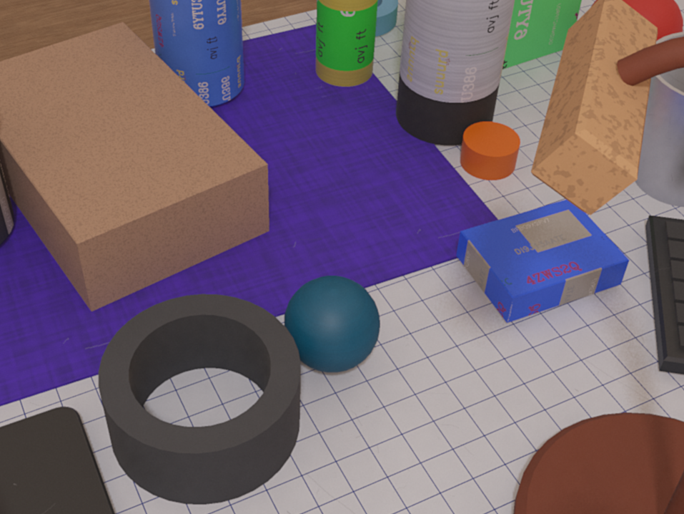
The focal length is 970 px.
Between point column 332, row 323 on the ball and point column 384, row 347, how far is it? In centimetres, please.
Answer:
6.5 cm
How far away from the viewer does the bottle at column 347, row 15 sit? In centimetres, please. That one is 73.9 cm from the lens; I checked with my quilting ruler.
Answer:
73.9 cm
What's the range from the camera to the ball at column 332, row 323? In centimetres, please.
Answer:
54.1 cm
